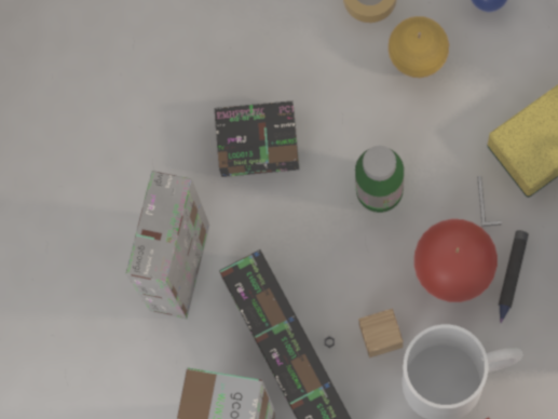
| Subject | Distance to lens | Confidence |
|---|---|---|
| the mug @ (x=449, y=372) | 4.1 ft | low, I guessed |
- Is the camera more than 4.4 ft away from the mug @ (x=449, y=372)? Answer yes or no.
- Yes.
